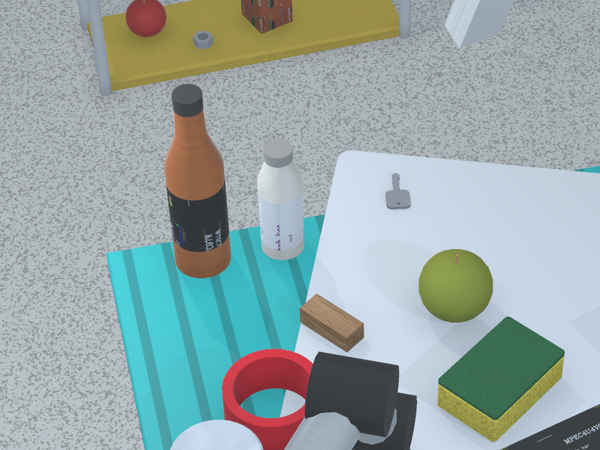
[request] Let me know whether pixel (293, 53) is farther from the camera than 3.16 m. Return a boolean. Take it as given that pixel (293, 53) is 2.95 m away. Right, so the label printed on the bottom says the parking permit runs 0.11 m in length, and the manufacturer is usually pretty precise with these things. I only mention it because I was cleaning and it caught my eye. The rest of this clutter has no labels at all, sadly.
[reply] false
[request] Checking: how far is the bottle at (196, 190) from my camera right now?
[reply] approx. 1.59 m
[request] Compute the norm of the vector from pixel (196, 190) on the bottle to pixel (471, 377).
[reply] approx. 0.3 m
